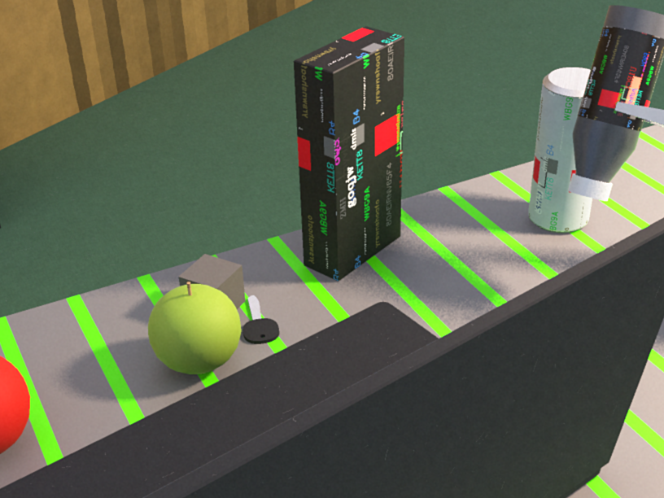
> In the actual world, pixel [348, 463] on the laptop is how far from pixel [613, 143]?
0.395 meters
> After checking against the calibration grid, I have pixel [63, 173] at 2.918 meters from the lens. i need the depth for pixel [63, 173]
2.918 meters
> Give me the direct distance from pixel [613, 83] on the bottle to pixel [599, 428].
0.261 meters
